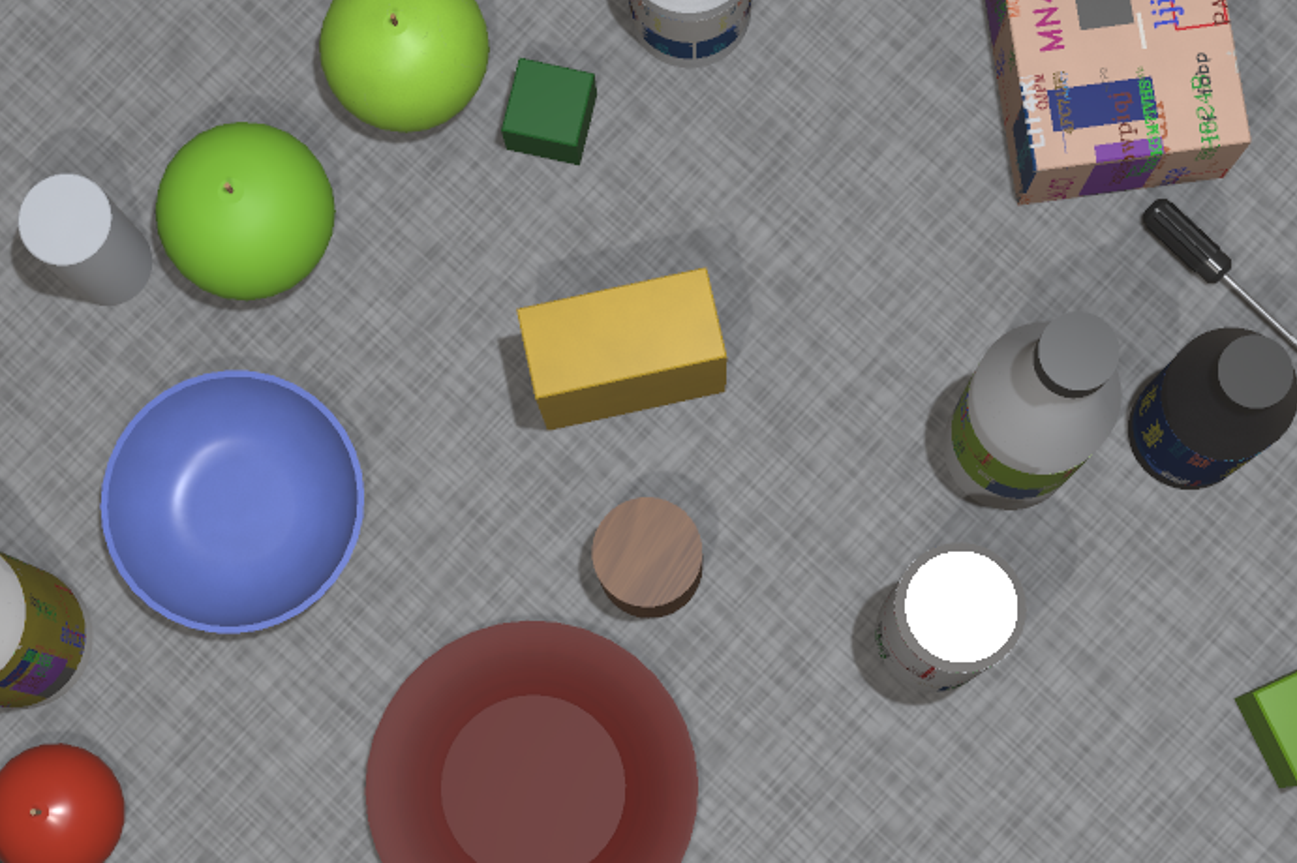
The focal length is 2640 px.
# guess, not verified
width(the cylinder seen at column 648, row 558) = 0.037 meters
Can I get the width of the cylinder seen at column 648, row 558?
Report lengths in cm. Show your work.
Depth ≈ 115.4 cm
Edge pixels: (594, 558), (701, 558)
Apparent span = 701 - 594 = 107 px
True span = depth · apparent span / focal length = 115.4 · 107 / 2640 = 4.7 cm
